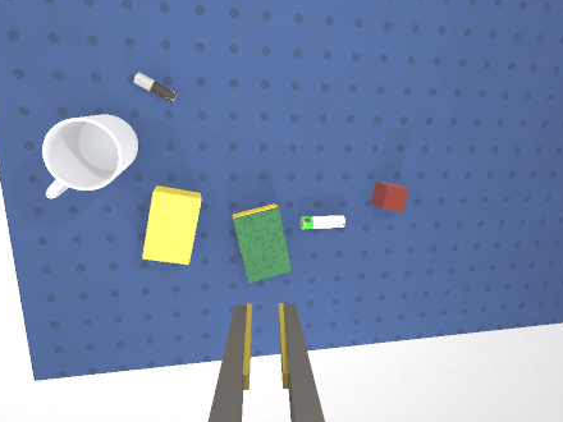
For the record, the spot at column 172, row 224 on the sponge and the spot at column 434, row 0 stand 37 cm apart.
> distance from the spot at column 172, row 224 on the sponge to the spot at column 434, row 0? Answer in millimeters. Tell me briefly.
Straight line: 370 millimeters.
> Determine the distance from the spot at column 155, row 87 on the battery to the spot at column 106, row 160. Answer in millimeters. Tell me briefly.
Straight line: 89 millimeters.
